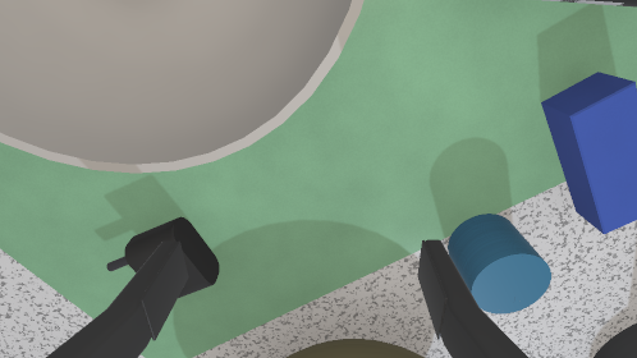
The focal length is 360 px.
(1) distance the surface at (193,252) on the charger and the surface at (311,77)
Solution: I'd say 10.7 centimeters.
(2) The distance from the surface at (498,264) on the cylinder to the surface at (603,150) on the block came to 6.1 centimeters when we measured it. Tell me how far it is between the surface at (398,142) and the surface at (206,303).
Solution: It comes to 13.5 centimeters.
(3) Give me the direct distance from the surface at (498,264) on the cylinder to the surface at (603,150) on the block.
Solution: 6.1 centimeters
